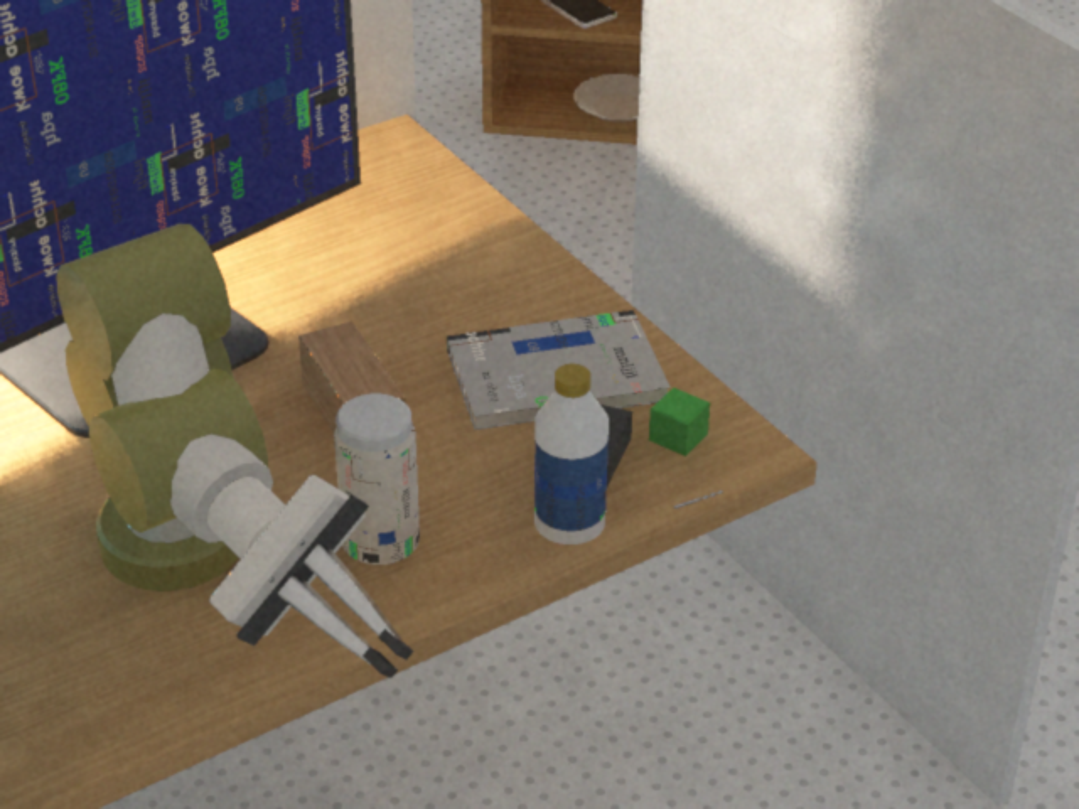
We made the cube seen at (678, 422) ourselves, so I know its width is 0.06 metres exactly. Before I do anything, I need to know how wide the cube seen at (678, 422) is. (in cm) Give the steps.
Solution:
Real size = 6.0 cm (given)
No estimate is needed, so the answer is 6.0 cm.
